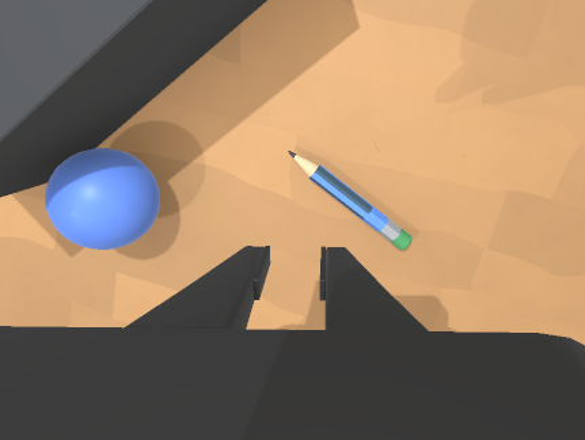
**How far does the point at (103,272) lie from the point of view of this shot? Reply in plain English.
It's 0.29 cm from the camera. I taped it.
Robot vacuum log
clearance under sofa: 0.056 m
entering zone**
It looks closer to 0.288 m, so I'd double-check that 0.29 cm.

